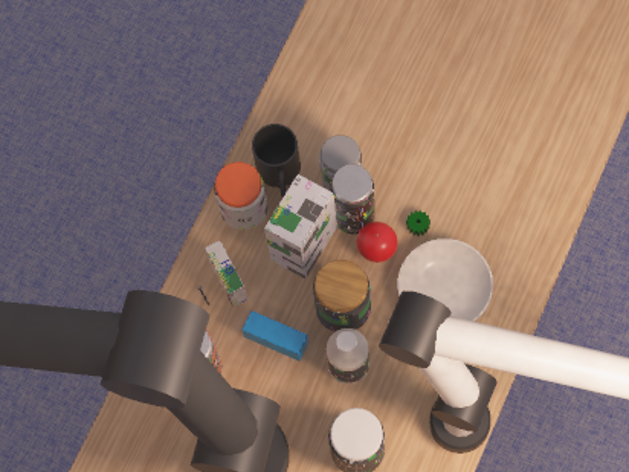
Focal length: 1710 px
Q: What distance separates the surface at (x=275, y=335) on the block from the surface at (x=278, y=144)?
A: 1.1 ft
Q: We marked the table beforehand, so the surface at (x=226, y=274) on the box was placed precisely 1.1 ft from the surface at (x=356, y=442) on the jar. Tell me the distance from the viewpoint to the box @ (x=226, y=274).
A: 8.5 ft
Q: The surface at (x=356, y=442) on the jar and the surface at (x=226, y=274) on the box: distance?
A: 1.1 ft
